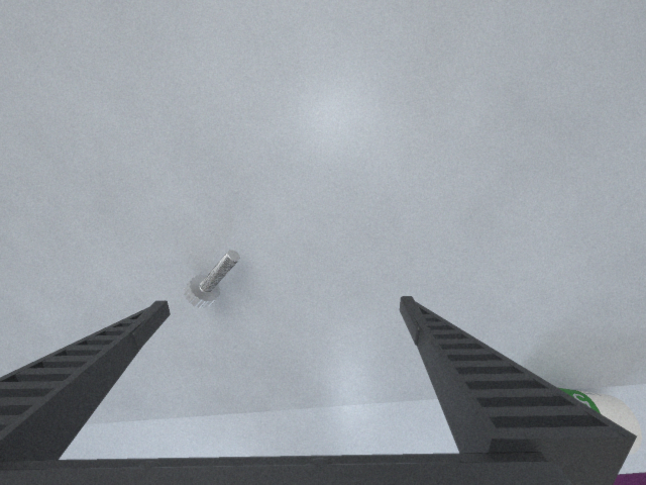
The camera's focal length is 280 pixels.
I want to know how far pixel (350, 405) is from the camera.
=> 23.2 cm
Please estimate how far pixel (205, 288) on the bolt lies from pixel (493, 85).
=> 17.2 cm
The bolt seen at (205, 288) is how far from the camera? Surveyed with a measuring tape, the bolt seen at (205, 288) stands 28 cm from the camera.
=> 28 cm
